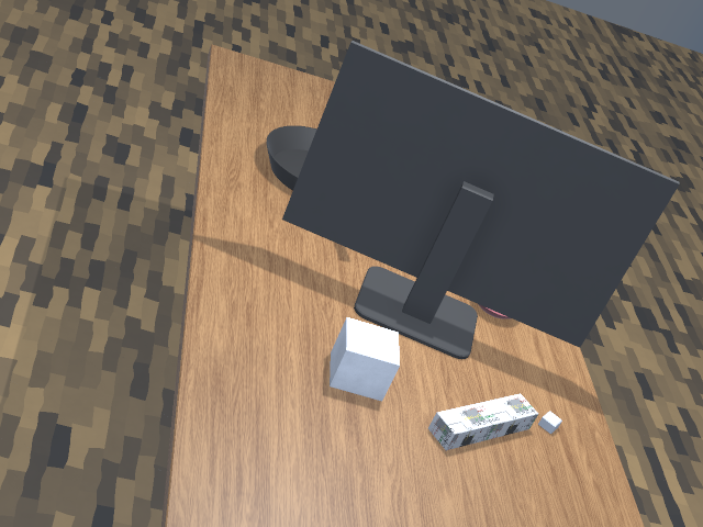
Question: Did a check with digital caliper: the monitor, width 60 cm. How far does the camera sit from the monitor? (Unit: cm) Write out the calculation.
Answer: Physical size = 60.0 cm (your figure)
Edges: (306, 157), (614, 290)
Apparent size = sqrt((614 - 306)^2 + (290 - 157)^2) = 335 px
Focal length: about 1120 px
Distance from the camera = focal length * physical size / apparent size = 1120 * 60.0 / 335 = 200.6 cm
